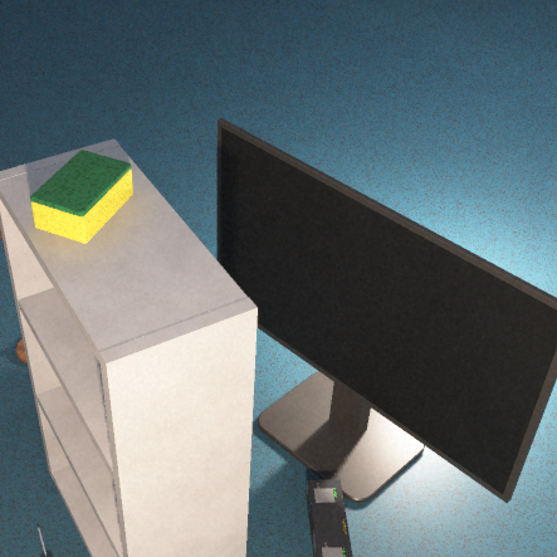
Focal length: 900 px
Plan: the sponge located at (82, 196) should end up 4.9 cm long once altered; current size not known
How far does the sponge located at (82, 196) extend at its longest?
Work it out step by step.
Depth ≈ 92.2 cm
Edges: (48, 230), (115, 160)
Span in the image = √((115 - 48)² + (230 - 160)²) = 97 px
True span = depth · span in the image / focal length = 92.2 · 97 / 900 = 9.9 cm
